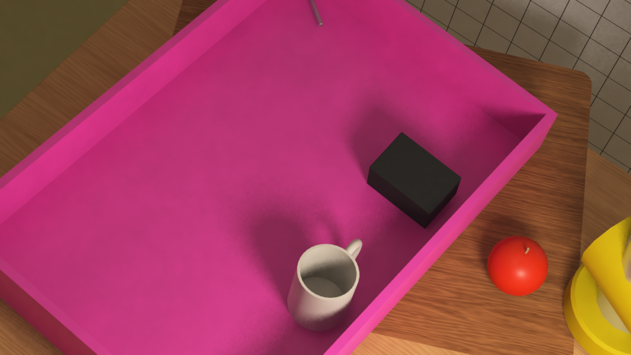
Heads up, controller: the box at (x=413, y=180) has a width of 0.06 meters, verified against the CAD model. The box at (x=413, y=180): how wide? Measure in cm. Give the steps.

Physical size = 6.0 cm (from the question)
So the width is 6.0 cm.
